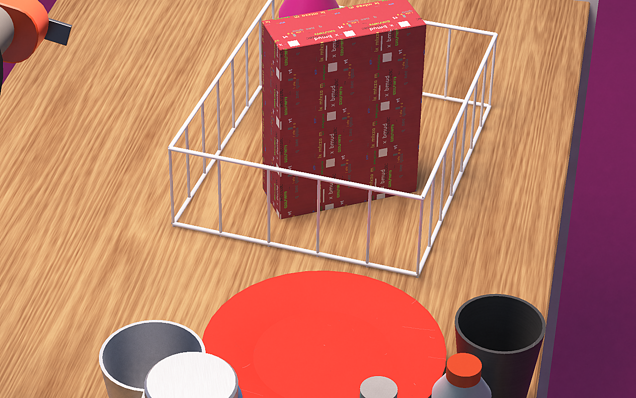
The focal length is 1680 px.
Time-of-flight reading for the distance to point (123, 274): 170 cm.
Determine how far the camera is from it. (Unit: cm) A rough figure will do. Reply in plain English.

Point (123, 274) is at a depth of 170 cm.

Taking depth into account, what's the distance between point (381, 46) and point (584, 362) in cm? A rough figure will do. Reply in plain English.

The straight-line distance between point (381, 46) and point (584, 362) is 135 cm.

